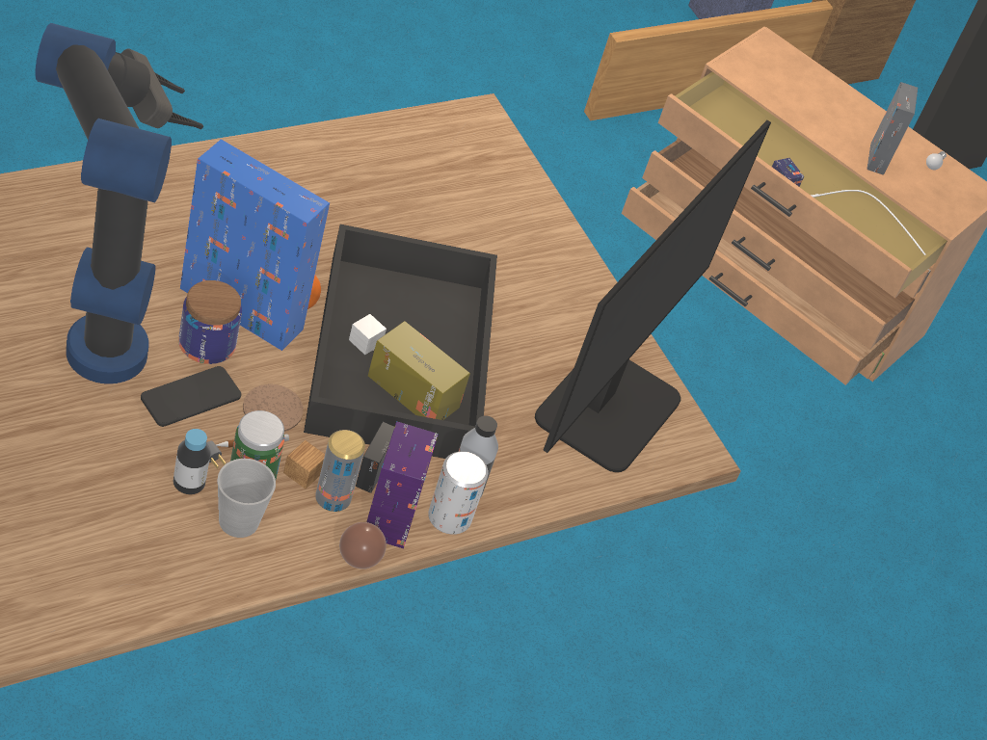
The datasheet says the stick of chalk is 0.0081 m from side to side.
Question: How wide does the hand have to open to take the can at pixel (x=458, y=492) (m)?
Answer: 0.06 m

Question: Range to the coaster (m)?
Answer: 2.89 m

